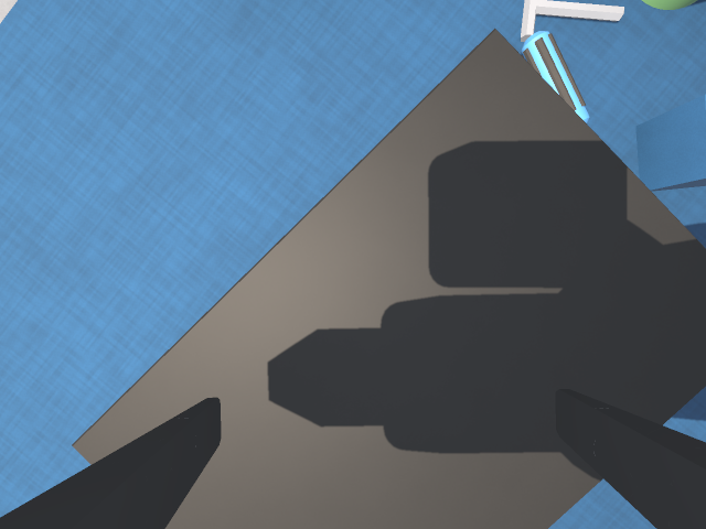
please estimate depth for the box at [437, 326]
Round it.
0.13m

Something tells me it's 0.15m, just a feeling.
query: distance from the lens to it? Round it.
0.13m

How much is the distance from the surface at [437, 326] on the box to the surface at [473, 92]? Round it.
0.09m

